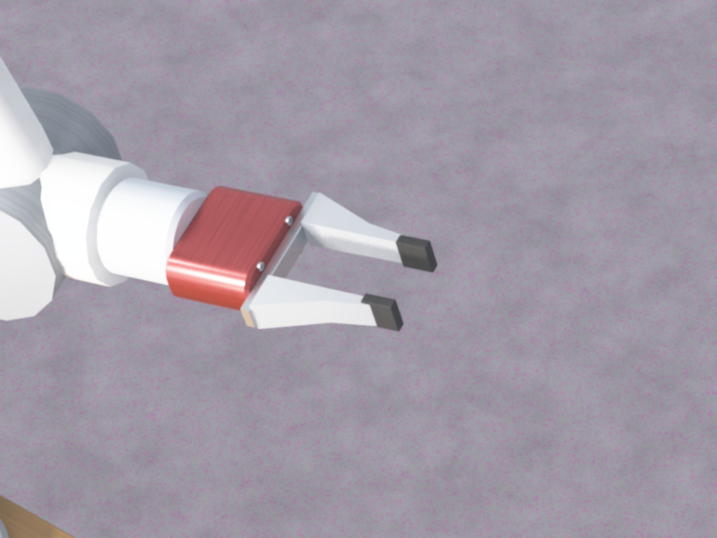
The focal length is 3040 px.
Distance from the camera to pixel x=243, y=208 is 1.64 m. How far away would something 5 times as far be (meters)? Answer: 8.2 m
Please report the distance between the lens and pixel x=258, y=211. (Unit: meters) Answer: 1.64 m
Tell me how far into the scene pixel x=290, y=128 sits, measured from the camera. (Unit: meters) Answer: 3.67 m
